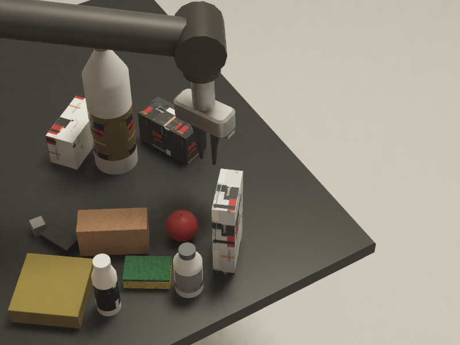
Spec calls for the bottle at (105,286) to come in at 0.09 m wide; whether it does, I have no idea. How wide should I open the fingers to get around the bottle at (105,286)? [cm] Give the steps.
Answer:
Depth: about 154.0 cm
Endpoints: (93, 286), (117, 282)
Apparent span = sqrt((117 - 93)^2 + (286 - 282)^2) = 24 px
Focal length: about 900 px
Real span = depth * apparent span / focal length = 154.0 * 24 / 900 = 4.1 cm
